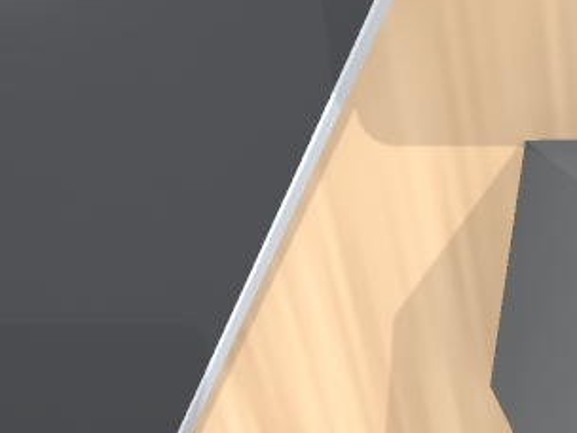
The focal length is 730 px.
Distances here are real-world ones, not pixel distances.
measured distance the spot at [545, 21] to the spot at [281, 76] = 1.3 inches
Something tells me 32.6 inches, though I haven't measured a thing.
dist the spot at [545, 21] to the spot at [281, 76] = 1.3 inches
